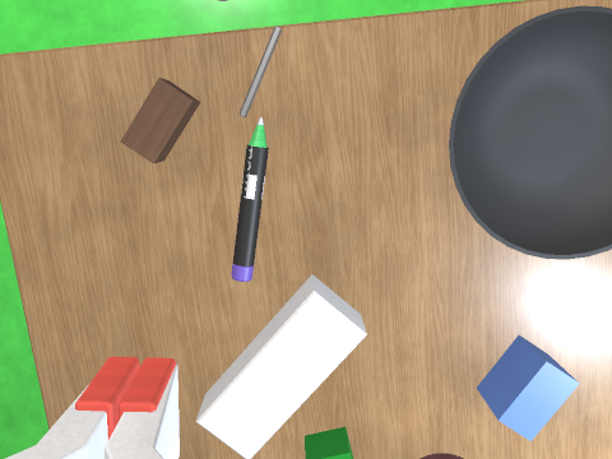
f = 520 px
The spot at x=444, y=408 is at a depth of 41.3 cm.
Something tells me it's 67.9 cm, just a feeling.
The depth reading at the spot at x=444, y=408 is 41.3 cm.
